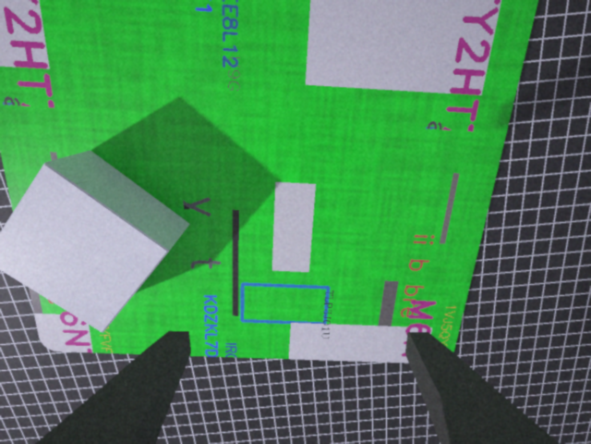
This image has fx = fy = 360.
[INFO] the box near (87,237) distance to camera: 19 centimeters
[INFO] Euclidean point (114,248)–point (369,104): 16.4 centimeters
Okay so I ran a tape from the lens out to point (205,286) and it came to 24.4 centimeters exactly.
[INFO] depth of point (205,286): 24.4 centimeters
